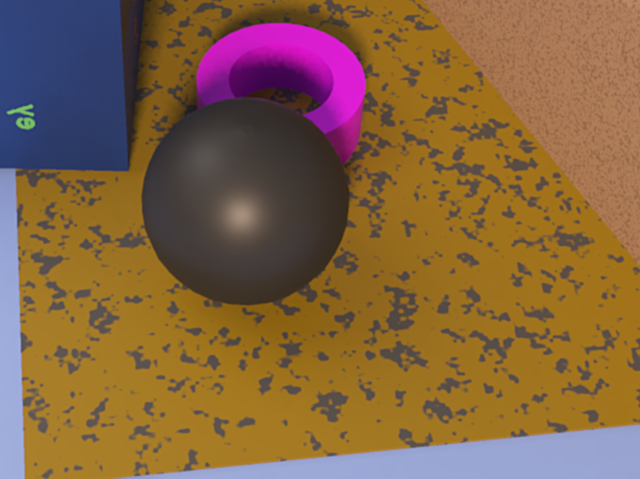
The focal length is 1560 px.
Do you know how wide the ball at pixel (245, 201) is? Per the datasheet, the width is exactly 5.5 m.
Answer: It looks closer to 5.5 centimeters, so I'd double-check that 5.5 m.
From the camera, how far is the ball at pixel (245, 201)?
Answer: 39.9 centimeters.
